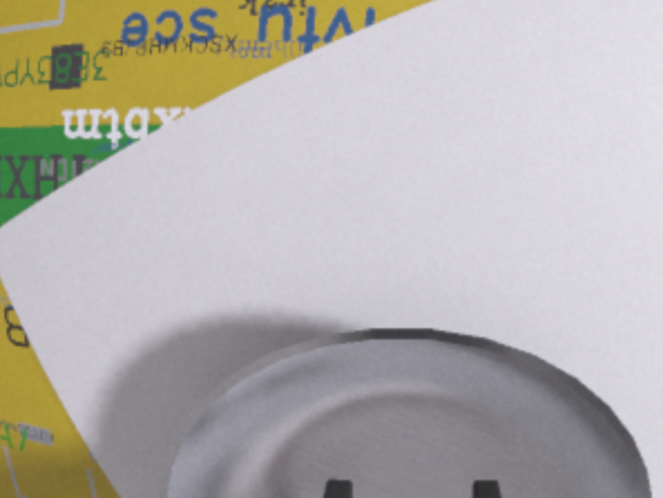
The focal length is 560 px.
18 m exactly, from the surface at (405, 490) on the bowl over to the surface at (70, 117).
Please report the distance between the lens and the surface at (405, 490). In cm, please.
18.8 cm, roughly.
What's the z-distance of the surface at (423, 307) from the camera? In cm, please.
Close to 17.8 cm.
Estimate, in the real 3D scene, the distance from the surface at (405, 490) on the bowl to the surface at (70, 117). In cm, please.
It looks closer to 18.2 cm, so I'd double-check that 18 m.
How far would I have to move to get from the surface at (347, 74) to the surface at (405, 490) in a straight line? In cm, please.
It's about 14.5 cm.
